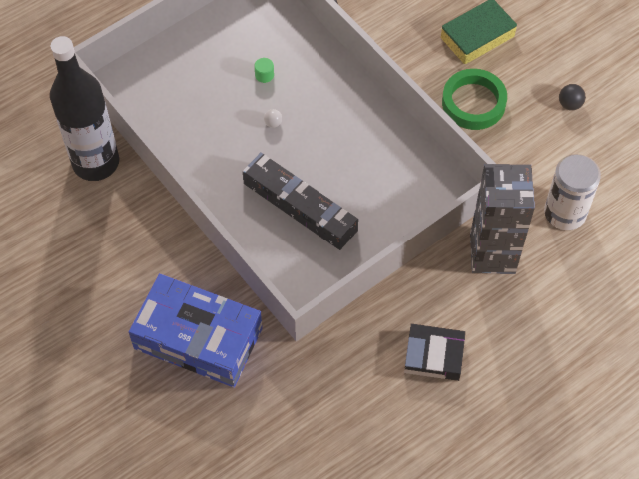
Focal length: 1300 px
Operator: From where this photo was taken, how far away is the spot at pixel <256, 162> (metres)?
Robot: Roughly 2.01 metres.
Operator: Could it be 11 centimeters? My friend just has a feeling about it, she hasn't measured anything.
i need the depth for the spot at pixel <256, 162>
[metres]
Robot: Roughly 2.01 metres.
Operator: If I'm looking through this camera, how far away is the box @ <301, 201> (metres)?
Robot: Roughly 1.97 metres.
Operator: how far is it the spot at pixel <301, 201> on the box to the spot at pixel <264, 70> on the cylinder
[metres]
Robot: Roughly 0.26 metres.
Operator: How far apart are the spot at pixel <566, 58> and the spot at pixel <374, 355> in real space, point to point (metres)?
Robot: Roughly 0.63 metres.
